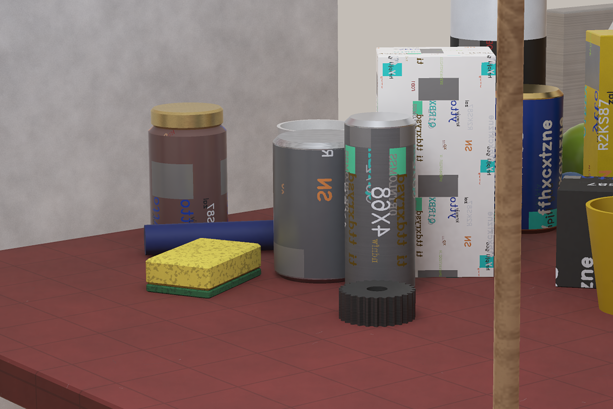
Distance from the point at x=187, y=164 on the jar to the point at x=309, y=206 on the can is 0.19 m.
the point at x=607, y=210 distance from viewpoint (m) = 1.4
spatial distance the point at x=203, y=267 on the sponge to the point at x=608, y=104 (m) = 0.35
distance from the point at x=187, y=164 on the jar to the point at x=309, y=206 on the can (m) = 0.19
